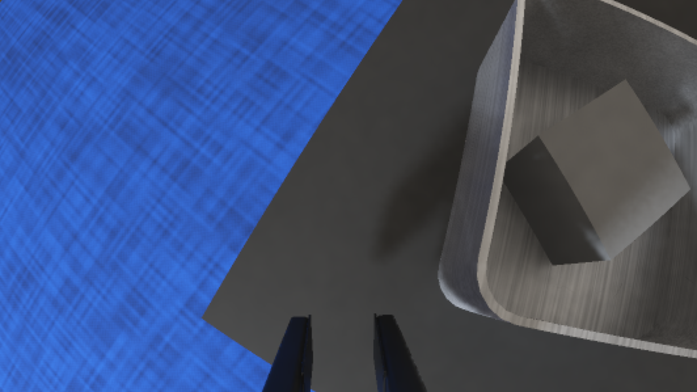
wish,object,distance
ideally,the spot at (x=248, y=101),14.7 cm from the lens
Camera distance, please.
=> Around 18.9 cm.
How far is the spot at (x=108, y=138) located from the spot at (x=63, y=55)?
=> About 6.8 cm.
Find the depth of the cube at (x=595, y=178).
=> Roughly 12.6 cm from the viewpoint.
